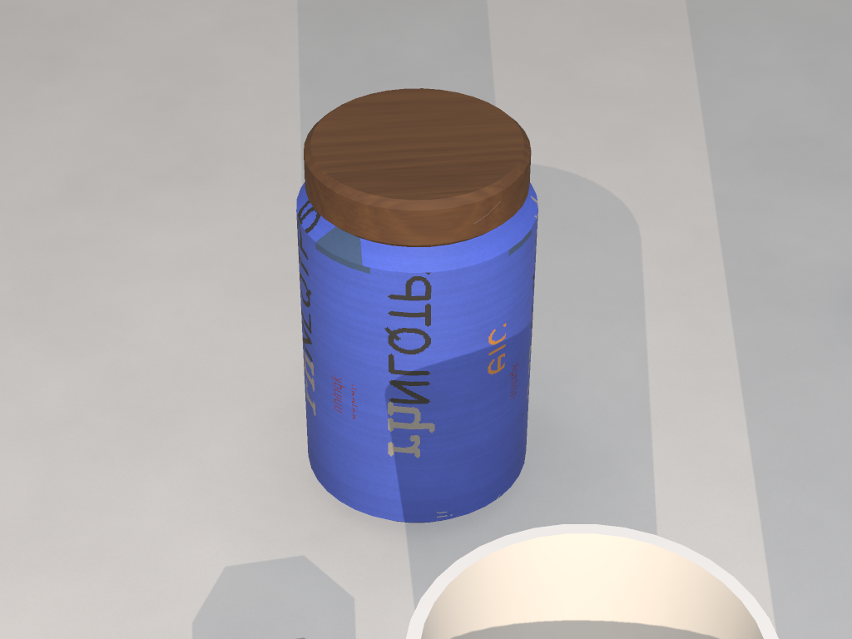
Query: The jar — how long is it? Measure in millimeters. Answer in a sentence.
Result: The overall length of the jar works out to 127 mm.
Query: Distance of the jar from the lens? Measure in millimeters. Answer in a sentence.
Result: The camera sees the jar at a depth of 477 mm.
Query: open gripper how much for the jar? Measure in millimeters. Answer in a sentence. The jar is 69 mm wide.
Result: The span of the jar from edge to edge is 69 mm.
